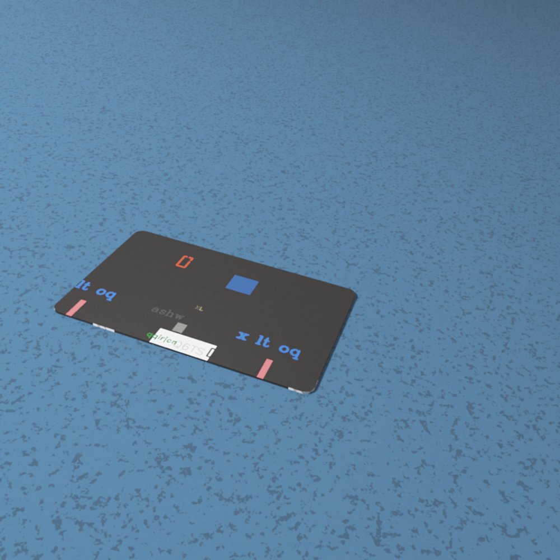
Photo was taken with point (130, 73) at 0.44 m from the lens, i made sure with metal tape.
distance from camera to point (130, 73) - 0.44 m
